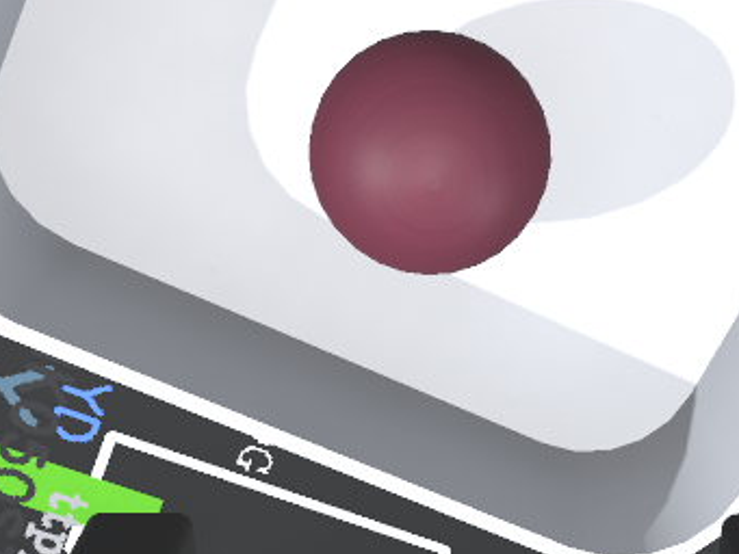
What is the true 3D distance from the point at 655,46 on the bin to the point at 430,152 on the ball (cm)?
9 centimetres.
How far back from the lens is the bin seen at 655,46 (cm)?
35 centimetres.
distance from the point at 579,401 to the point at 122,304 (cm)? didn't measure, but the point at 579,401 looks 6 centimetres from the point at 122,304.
14 centimetres.
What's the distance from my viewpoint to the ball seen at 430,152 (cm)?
29 centimetres.
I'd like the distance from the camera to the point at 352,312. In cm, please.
37 centimetres.
